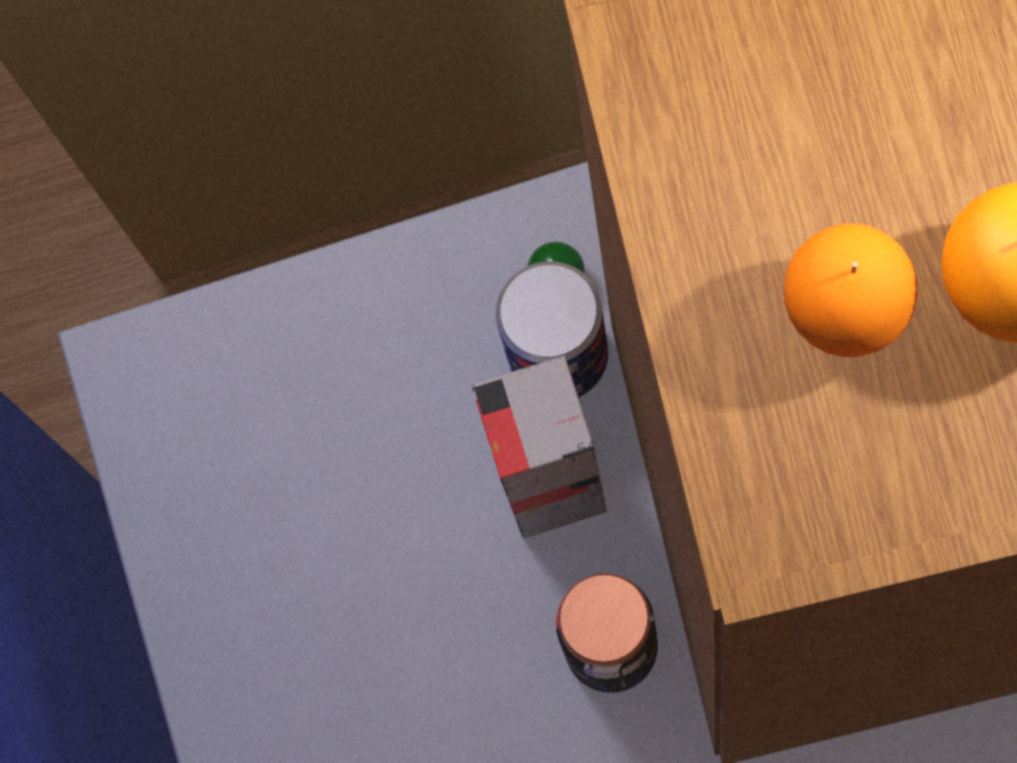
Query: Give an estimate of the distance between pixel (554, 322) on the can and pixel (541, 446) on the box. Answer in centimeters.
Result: ~13 centimetres.
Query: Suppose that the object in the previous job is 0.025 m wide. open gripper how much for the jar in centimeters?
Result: ~6 centimetres.
